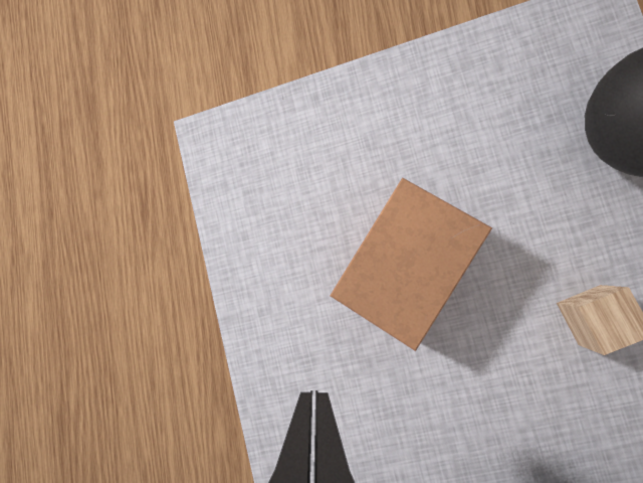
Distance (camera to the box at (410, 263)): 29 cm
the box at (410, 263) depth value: 29 cm.
